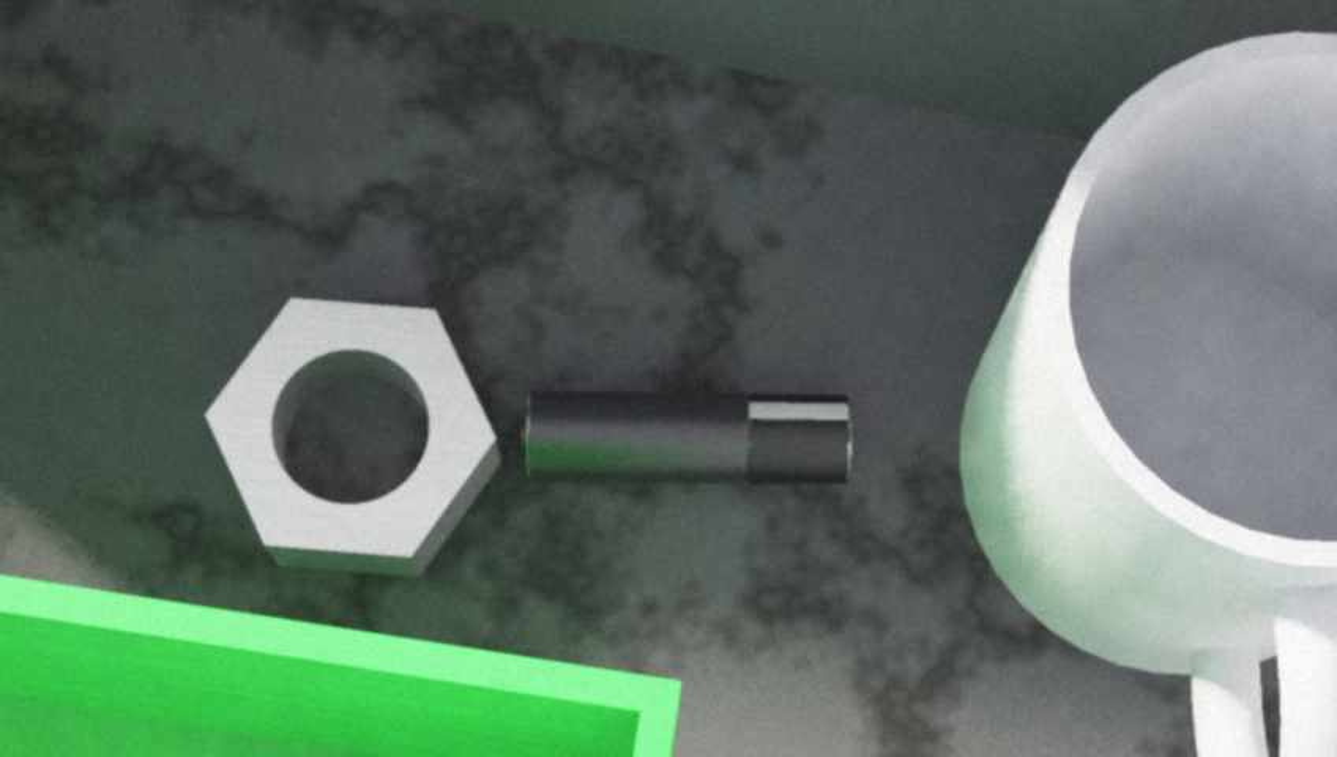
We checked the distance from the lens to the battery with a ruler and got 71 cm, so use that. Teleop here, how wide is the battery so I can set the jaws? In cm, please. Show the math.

Distance = 71.0 cm (from the question)
Opposite edges: (685, 483), (686, 393)
Apparent size = sqrt((686 - 685)**2 + (483 - 393)**2) = 90 px
Focal length ~ 3290 px
Physical size = distance * apparent size / focal length = 71.0 * 90 / 3290 = 1.9 cm
